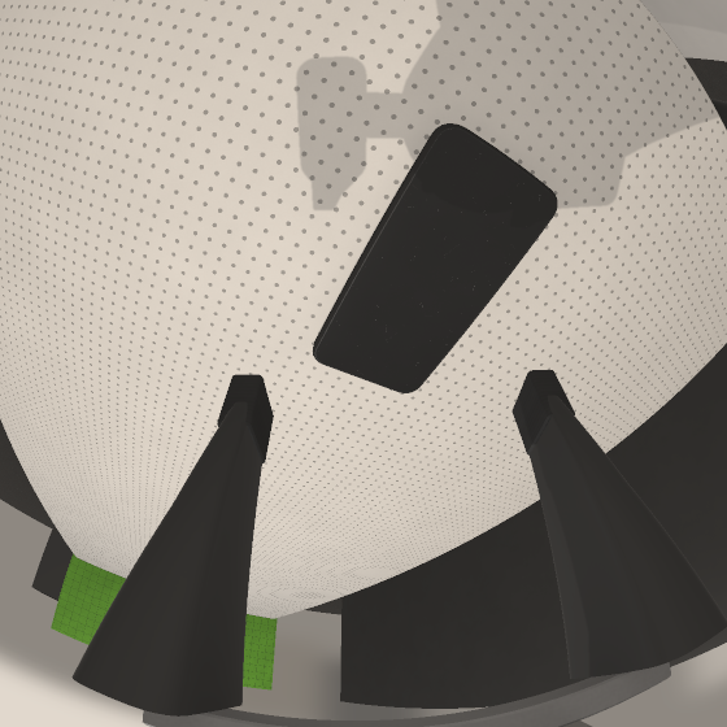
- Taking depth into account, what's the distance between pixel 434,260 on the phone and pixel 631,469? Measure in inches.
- ~20.9 inches
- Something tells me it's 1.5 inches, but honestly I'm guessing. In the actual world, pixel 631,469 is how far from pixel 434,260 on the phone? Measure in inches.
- ~20.9 inches
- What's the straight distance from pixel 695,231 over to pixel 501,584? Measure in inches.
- ~26.2 inches
